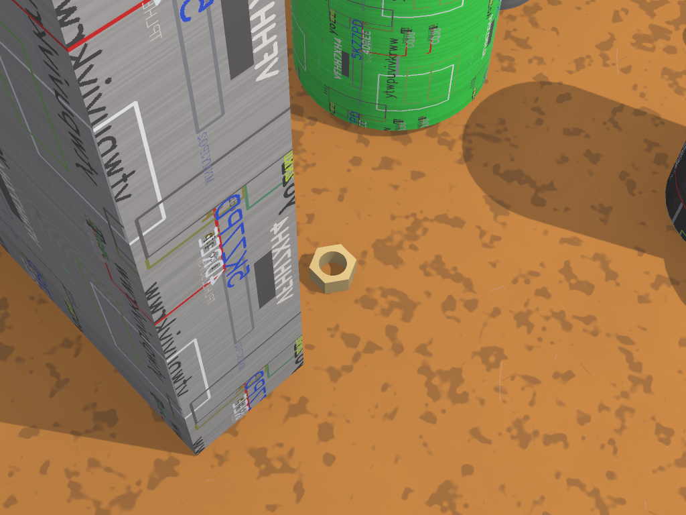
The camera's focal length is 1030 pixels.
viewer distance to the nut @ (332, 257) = 401 mm
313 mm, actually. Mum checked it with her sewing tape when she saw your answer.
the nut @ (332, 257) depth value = 313 mm
